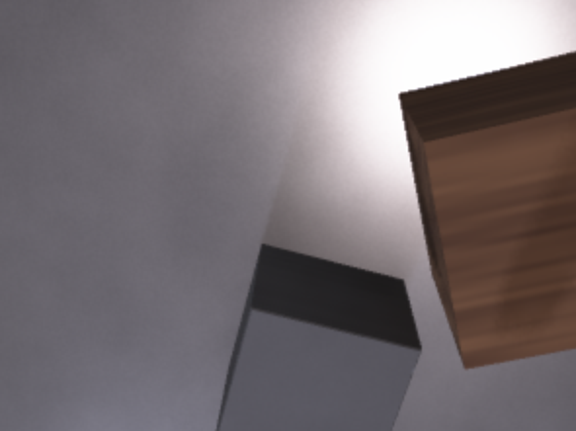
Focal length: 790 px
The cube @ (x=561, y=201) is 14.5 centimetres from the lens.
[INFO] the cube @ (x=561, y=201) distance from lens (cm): 14.5
